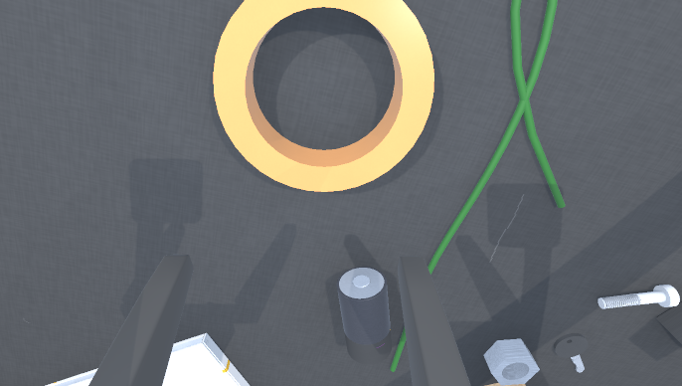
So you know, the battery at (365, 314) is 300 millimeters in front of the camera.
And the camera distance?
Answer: 300 millimeters
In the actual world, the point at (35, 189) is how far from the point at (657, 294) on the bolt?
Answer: About 517 millimeters
